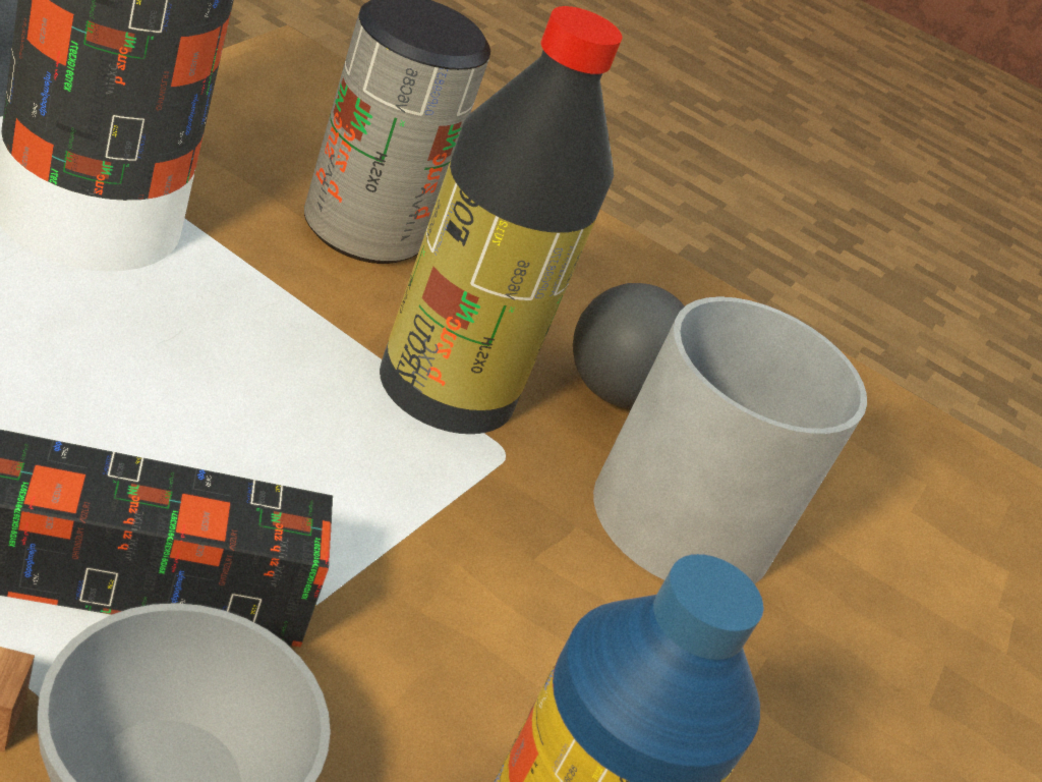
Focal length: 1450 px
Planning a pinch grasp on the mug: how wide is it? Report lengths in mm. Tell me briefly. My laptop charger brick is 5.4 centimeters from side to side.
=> Around 85 mm, I'd say.
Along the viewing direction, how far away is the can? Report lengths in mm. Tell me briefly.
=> It's about 695 mm away.
